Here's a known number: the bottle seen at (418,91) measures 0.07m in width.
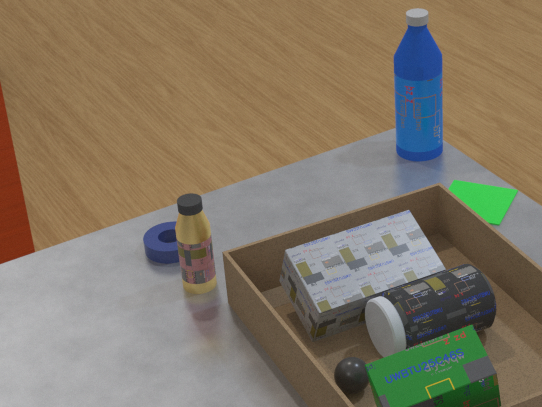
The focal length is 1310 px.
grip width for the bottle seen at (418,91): 0.07m
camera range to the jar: 1.53m
